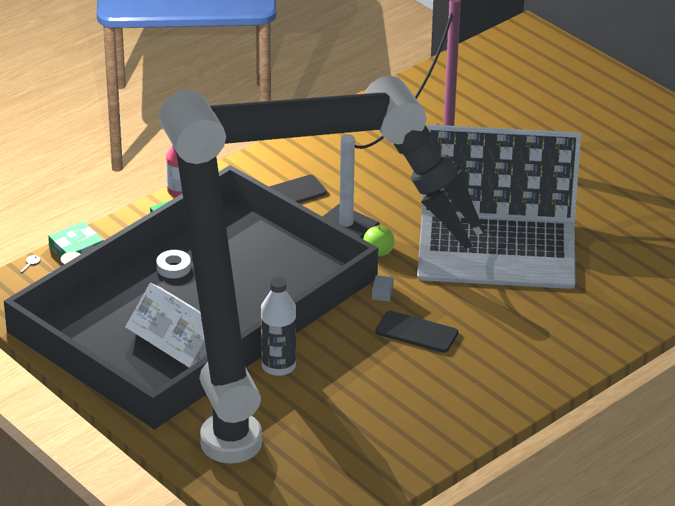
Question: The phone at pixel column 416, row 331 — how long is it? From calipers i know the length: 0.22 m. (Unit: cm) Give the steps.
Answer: Real size = 22.0 cm (your figure)
So the length is 22.0 cm.
